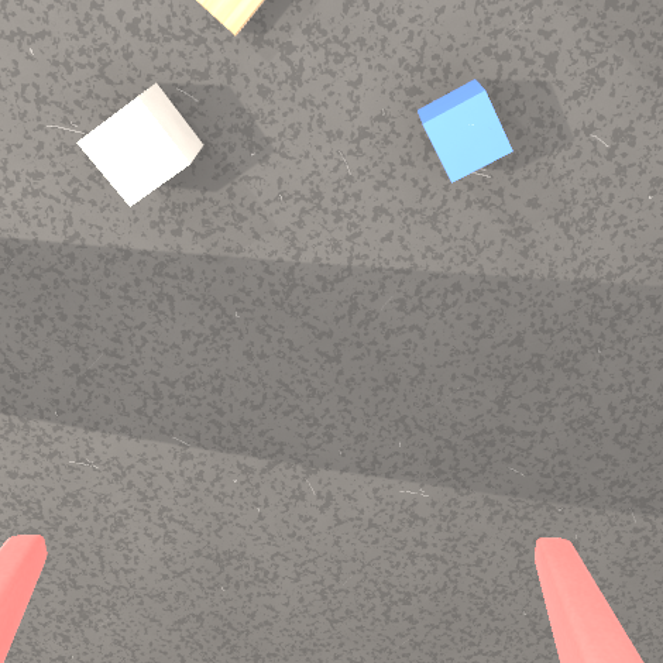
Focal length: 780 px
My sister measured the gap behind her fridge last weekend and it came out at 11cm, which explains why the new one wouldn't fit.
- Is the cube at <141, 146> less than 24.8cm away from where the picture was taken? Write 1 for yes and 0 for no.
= 0
